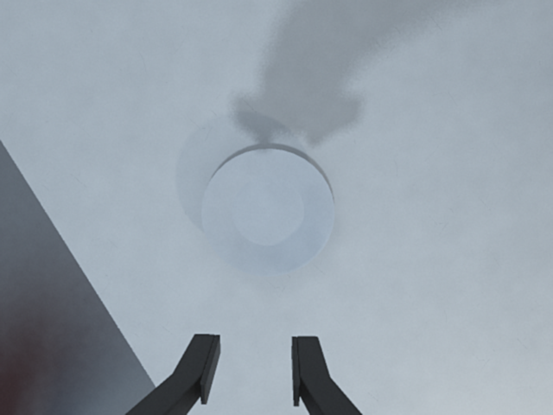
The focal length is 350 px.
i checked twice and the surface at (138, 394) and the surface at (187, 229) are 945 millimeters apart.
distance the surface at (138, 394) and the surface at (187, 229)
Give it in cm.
94.5cm
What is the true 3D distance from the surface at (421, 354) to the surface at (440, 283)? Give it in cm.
8.7cm
